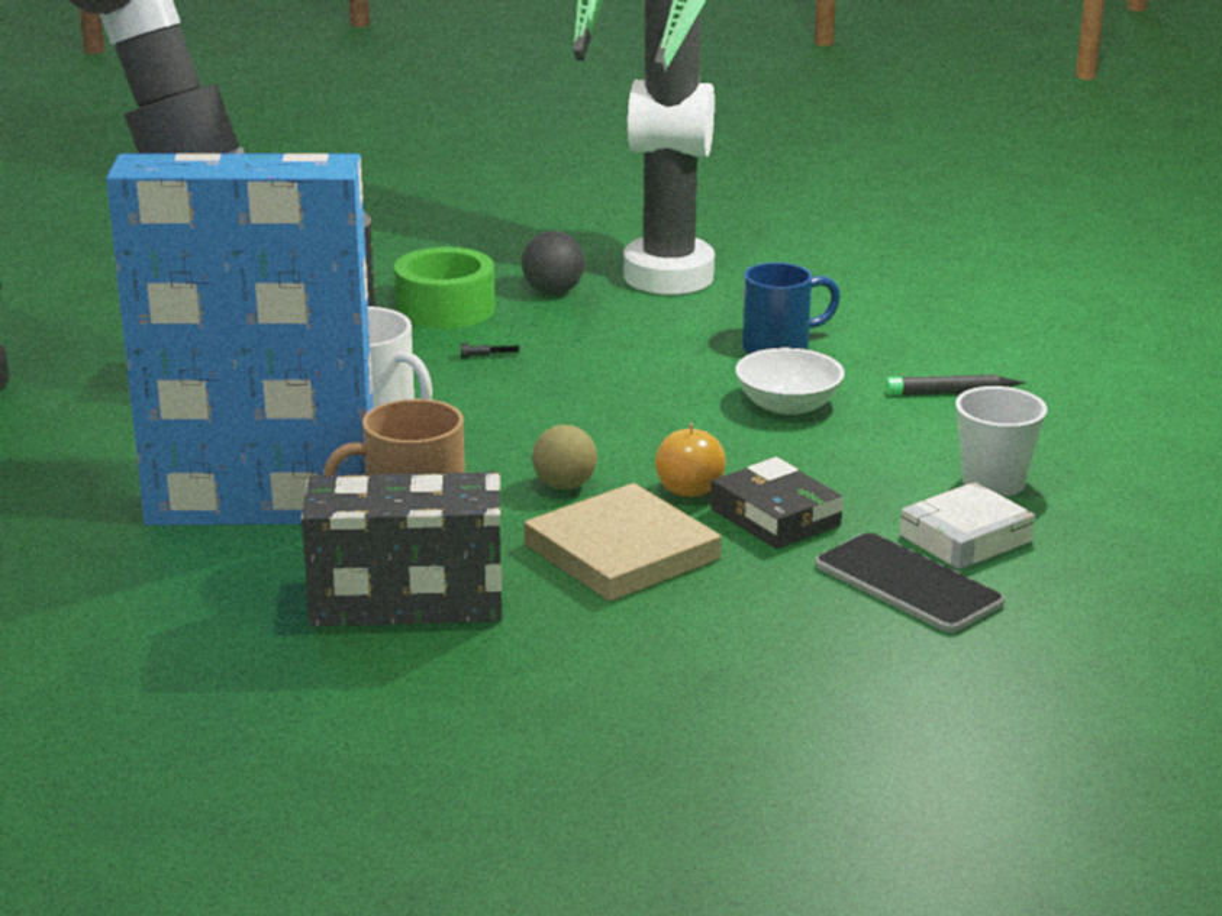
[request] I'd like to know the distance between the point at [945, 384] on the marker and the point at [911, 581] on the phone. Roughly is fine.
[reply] 0.4 metres.
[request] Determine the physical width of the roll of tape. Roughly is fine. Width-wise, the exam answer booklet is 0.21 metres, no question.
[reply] 0.1 metres.
